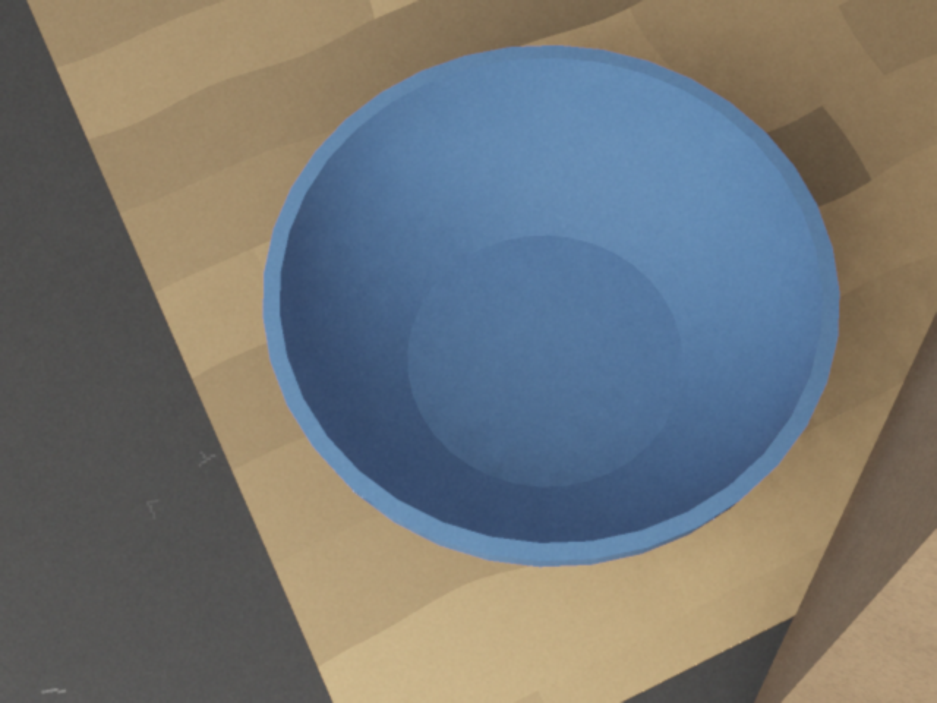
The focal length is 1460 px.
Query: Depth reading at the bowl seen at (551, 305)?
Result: 0.294 m.
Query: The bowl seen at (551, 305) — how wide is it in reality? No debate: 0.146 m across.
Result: 0.146 m.
